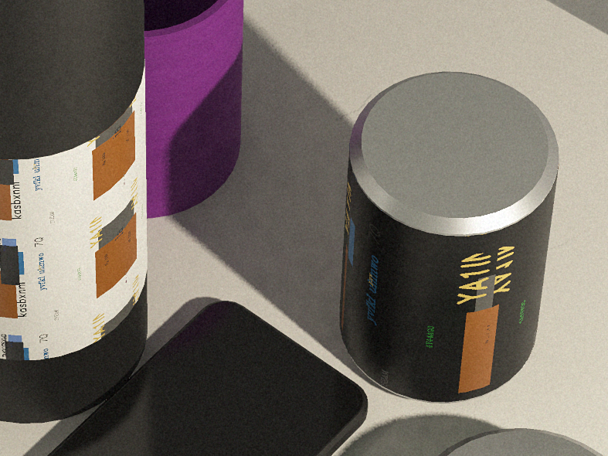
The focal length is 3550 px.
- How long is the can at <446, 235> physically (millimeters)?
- 126 mm.
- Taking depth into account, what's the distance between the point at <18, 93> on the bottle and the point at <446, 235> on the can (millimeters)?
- 168 mm.
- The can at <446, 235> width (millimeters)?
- 73 mm.
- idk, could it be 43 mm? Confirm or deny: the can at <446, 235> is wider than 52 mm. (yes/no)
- Yes.
